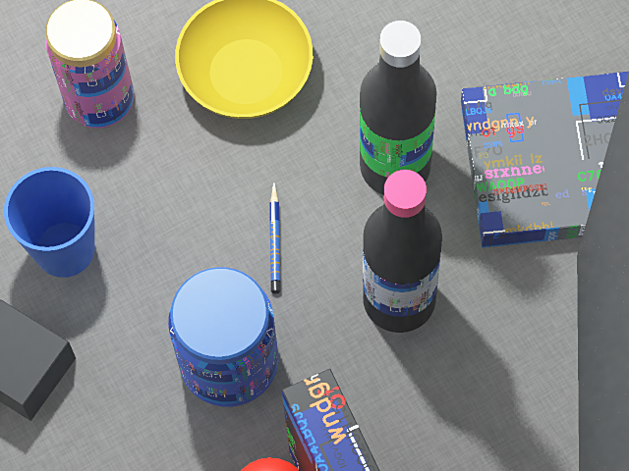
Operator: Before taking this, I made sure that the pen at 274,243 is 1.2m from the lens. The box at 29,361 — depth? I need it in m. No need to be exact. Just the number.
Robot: 1.1
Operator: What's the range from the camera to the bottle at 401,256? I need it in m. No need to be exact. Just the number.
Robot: 1.1
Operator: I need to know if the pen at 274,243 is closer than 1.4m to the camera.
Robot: Yes.
